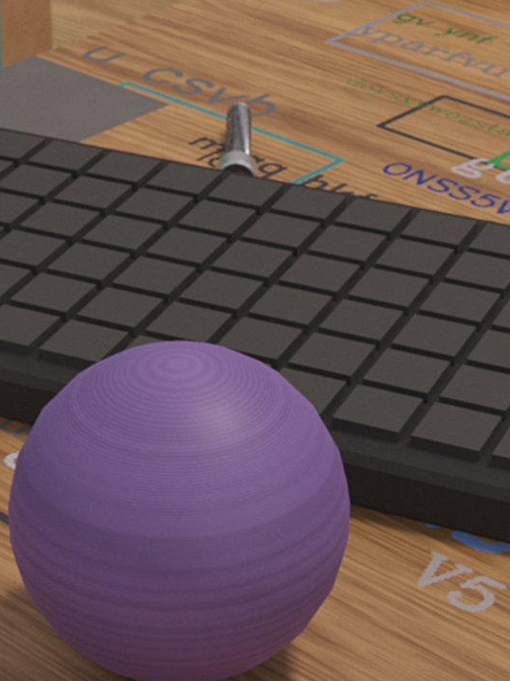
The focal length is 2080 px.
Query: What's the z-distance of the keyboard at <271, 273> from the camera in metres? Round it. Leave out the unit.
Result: 0.53
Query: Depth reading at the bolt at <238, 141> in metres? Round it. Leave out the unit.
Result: 0.62
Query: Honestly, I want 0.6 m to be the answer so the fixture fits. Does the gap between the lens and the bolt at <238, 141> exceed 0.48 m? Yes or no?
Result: Yes.
